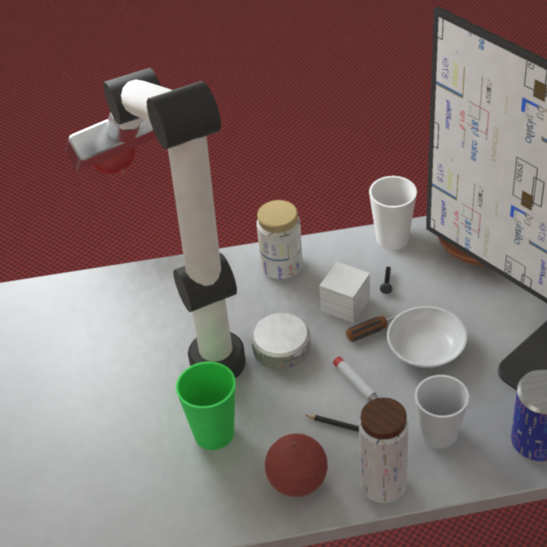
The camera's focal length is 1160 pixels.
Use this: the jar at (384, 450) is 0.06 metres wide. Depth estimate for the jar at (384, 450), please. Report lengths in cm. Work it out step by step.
Physical size = 6.0 cm (given)
Endpoints: (359, 450), (407, 450)
Apparent size = 407 - 359 = 48 px
Distance = focal length * physical size / apparent size = 1160 * 6.0 / 48 = 145.0 cm
